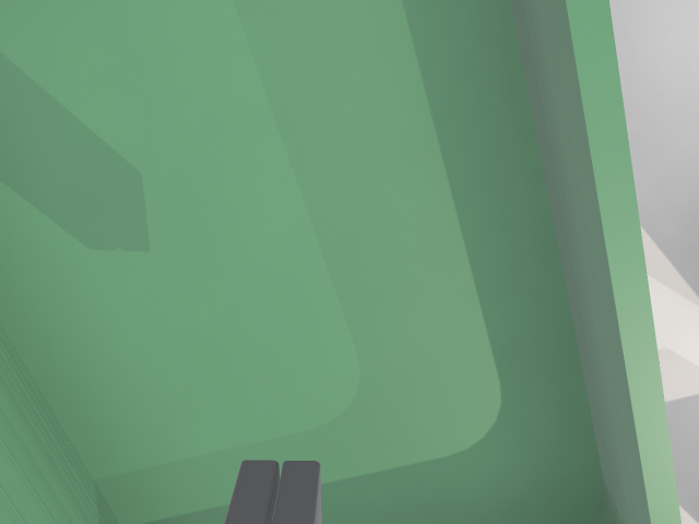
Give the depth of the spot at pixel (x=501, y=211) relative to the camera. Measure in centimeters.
approximately 16.3 centimetres
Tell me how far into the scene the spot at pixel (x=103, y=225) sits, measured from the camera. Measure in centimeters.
approximately 17 centimetres
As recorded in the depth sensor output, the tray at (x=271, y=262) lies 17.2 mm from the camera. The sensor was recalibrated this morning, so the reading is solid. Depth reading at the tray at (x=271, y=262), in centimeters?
I think there's been a mix-up: it looks like 17.2 centimetres, not 17.2 mm.
